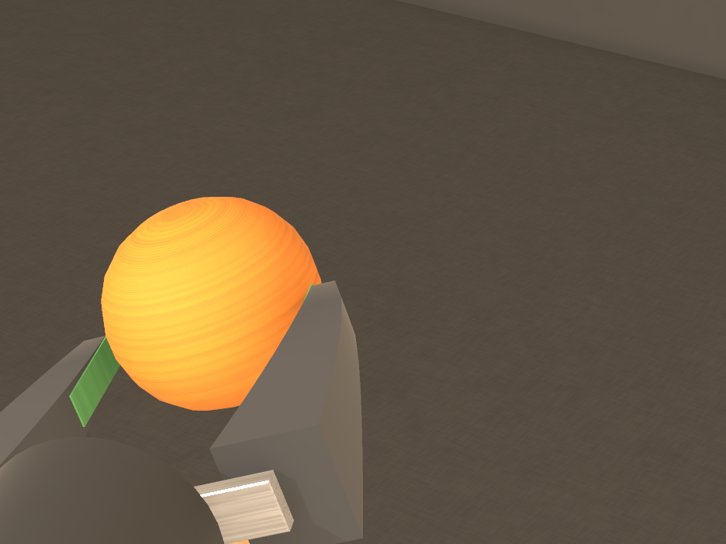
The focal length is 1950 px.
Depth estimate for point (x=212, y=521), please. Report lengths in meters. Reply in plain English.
The camera is separated from point (x=212, y=521) by 0.493m.
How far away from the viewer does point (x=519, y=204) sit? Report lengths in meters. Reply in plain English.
The distance from the camera to point (x=519, y=204) is 3.488m.
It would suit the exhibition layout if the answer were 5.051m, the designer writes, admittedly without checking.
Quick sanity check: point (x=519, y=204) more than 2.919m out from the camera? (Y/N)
Y
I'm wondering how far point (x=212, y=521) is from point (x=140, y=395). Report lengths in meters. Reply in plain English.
Taking depth into account, point (x=140, y=395) and point (x=212, y=521) are 2.369m apart.
